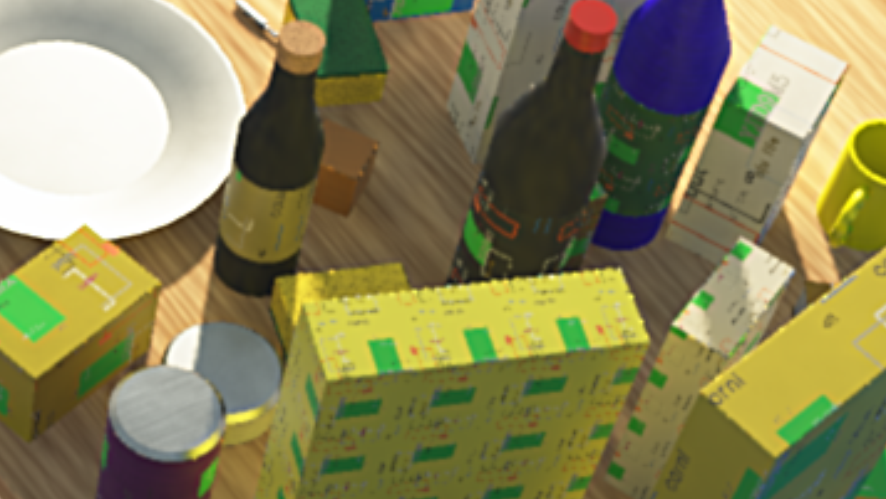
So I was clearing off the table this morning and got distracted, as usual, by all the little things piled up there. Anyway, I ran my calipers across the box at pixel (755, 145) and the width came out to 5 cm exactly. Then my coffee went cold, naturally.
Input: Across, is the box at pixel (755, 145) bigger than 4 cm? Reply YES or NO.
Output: YES
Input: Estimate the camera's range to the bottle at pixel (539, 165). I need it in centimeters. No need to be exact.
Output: 118 cm
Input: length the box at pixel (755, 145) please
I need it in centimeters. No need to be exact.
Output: 13 cm
